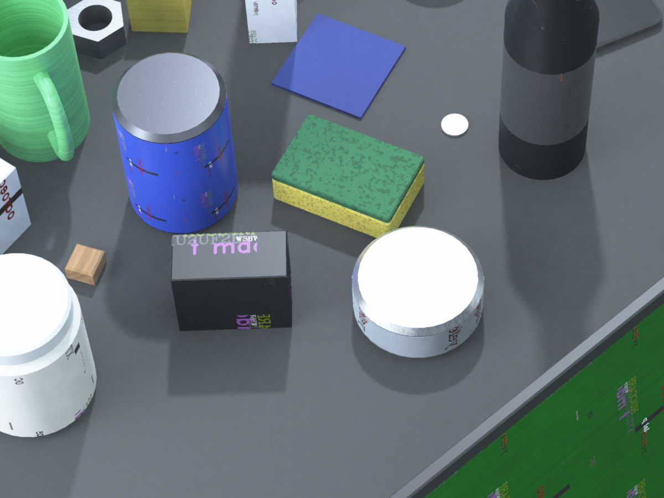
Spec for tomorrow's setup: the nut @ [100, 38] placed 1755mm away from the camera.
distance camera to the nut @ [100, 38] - 1503mm
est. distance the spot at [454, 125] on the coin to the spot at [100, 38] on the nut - 259mm
